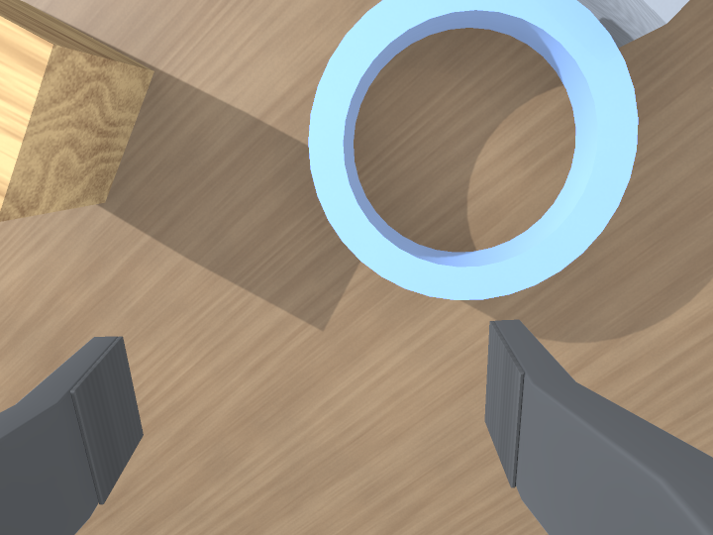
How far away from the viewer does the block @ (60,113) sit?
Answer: 157 millimetres
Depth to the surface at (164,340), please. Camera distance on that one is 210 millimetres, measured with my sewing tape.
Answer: 210 millimetres
